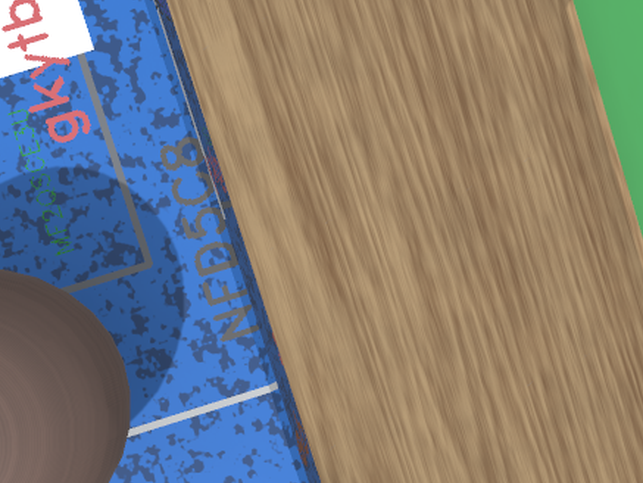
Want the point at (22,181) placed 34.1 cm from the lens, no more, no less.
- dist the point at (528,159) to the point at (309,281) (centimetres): 26.3
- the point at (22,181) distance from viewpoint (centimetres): 27.4
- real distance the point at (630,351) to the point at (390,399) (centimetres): 26
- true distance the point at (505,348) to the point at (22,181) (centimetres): 85.1
